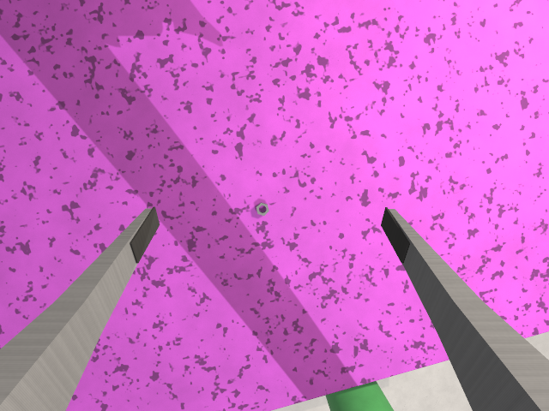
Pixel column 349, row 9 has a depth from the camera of 31 centimetres.
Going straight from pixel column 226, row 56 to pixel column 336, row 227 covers 22 centimetres.
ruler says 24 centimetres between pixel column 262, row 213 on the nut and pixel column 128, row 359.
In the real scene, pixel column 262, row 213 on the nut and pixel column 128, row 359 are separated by 24 centimetres, point to point.
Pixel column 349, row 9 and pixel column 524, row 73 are 23 centimetres apart.
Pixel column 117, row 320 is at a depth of 34 centimetres.
